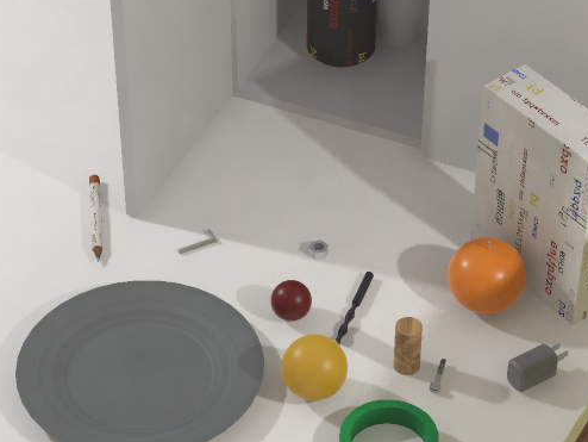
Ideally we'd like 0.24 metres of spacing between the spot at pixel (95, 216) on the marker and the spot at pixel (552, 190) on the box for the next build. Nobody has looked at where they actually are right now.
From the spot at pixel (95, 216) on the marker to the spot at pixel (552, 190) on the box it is 0.51 metres.
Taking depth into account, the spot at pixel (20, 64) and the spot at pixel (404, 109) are 0.46 metres apart.
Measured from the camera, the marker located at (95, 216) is 2.18 metres away.
